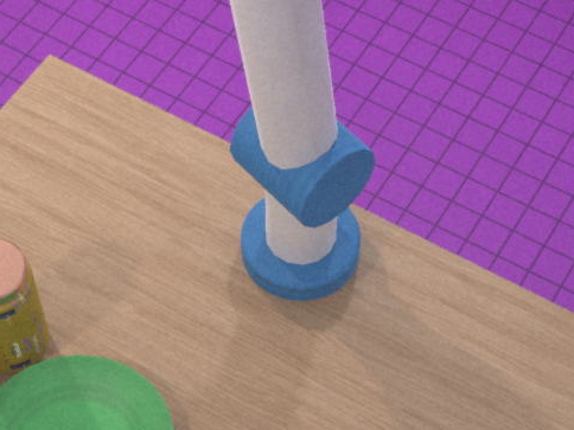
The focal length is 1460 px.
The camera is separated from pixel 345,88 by 2.62 meters.
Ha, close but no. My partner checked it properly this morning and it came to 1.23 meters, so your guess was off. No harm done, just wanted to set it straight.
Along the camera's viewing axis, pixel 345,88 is 1.23 meters out.
